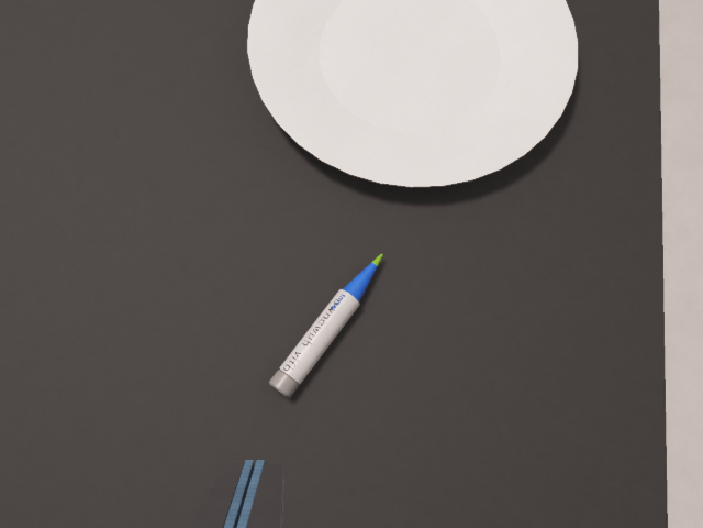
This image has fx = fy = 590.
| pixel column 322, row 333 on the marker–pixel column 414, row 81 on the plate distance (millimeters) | 190 |
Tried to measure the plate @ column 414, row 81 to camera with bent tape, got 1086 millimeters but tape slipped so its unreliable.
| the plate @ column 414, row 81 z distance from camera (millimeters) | 414 |
